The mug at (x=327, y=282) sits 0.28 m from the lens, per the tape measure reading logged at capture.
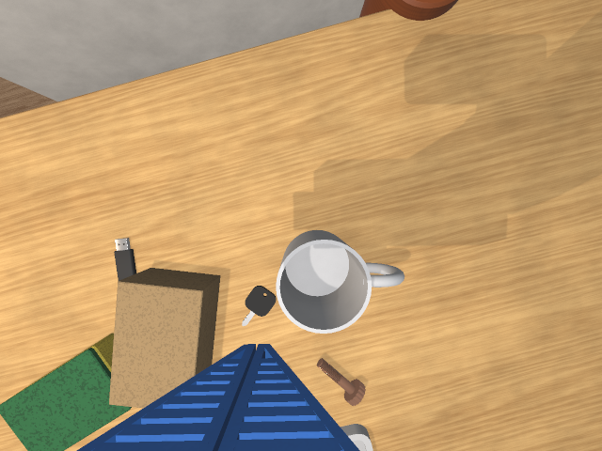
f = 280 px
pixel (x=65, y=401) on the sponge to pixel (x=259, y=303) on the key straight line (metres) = 0.19
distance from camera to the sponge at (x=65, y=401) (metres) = 0.25
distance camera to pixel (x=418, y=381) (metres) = 0.29
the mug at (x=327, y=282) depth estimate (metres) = 0.28
